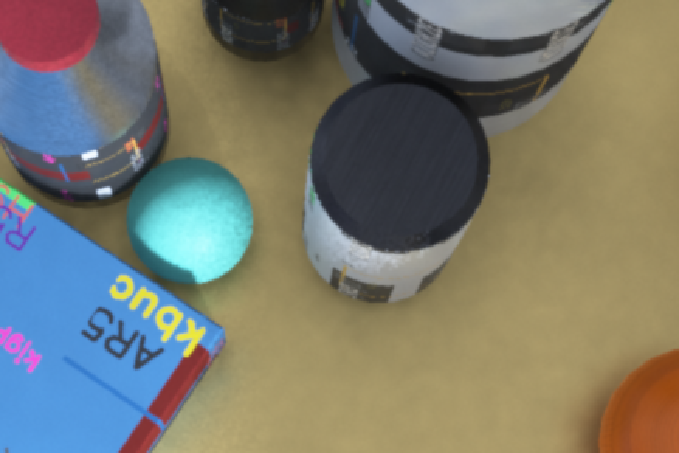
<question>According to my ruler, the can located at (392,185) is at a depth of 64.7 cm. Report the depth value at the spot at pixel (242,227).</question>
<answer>approx. 73.9 cm</answer>
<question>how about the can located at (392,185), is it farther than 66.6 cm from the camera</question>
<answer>no</answer>
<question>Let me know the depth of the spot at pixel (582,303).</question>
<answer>approx. 76.9 cm</answer>
